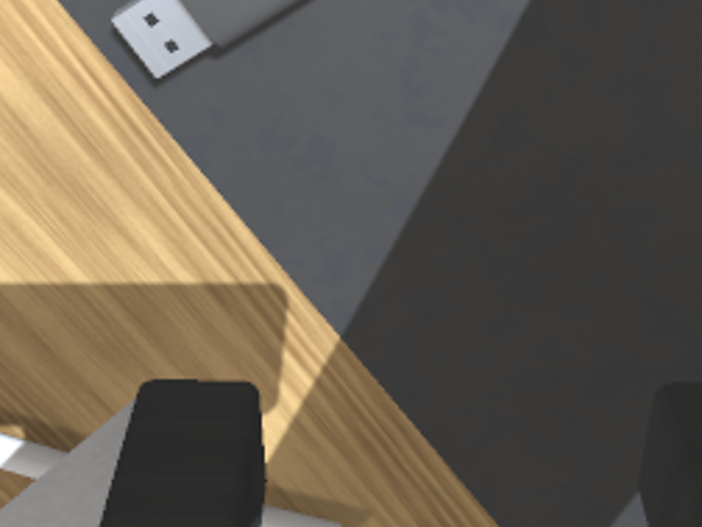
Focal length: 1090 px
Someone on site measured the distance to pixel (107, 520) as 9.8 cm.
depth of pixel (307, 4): 20.9 cm.
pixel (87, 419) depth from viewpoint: 26.6 cm.
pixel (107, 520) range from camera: 9.8 cm.
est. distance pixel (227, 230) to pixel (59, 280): 4 cm.
